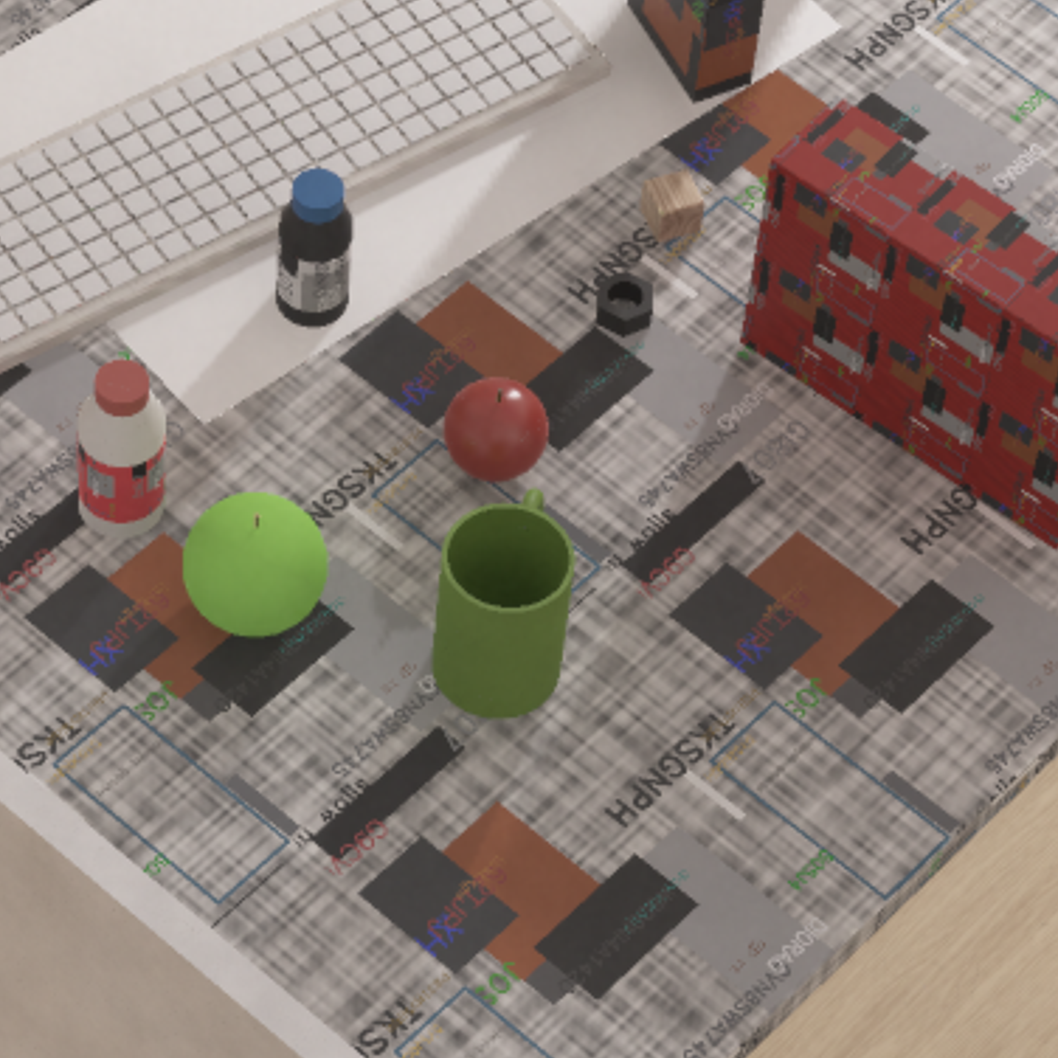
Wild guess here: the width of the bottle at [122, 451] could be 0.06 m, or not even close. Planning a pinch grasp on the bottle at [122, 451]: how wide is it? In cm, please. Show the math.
Depth ≈ 276.6 cm
Endpoints: (80, 448), (164, 448)
Span in pixels = 164 − 80 = 84 px
Focal length ≈ 5010 px
Real span = depth × span in pixels / focal length = 276.6 × 84 / 5010 = 4.6 cm
